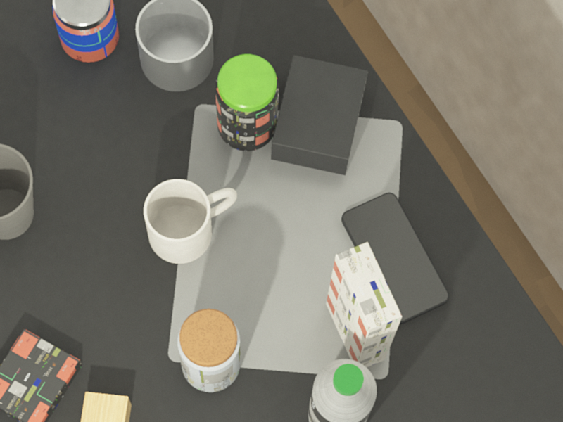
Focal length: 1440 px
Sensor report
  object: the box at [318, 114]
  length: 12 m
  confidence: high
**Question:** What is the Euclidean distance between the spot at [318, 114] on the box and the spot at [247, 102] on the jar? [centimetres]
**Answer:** 11 centimetres.

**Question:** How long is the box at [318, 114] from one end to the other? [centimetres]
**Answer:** 12 m can't be right. It looks like about 12 centimetres.

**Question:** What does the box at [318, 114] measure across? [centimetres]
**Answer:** 9 centimetres.

